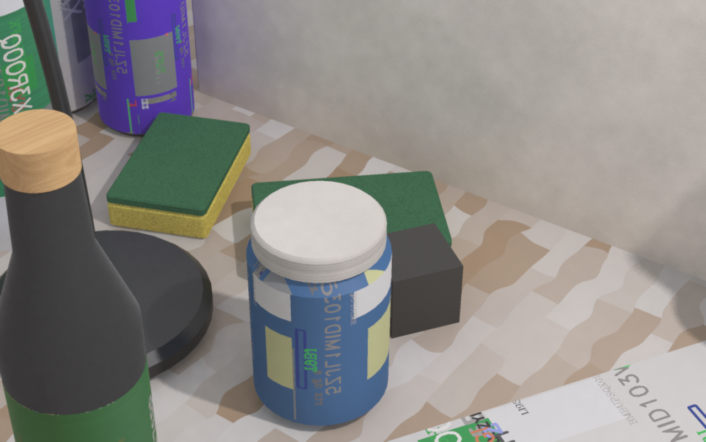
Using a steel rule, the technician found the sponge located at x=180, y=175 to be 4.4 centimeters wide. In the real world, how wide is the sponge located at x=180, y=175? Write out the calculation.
True size ≈ 4.4 cm (from the question)
Answer: 4.4 cm
